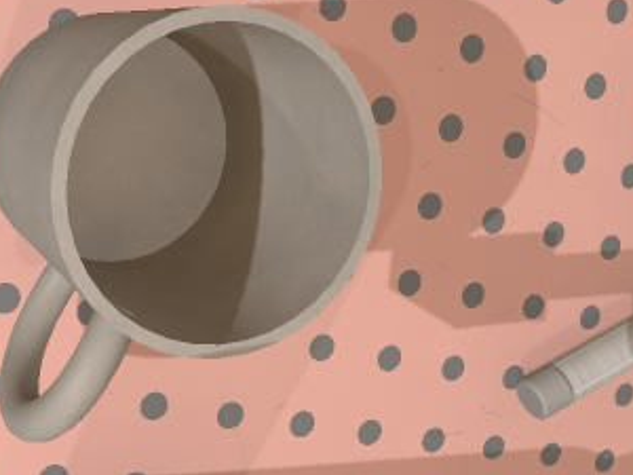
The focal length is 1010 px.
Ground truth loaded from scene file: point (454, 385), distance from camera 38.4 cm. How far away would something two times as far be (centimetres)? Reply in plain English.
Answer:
That comes to 76.8 cm.
